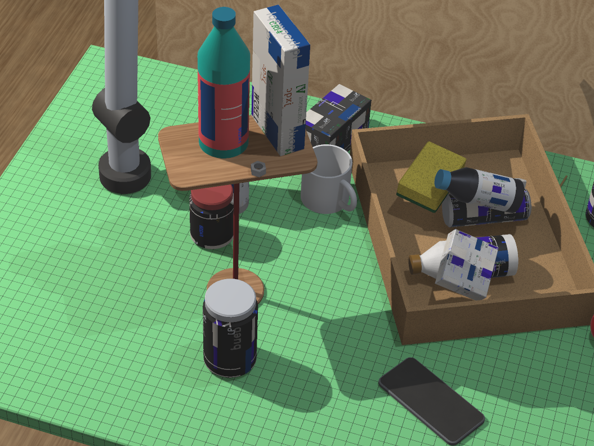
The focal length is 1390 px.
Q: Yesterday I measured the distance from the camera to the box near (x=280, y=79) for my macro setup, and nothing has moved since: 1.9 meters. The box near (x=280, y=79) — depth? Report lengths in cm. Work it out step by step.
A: Depth = 190.0 cm (as stated)
So the depth is 190.0 cm.
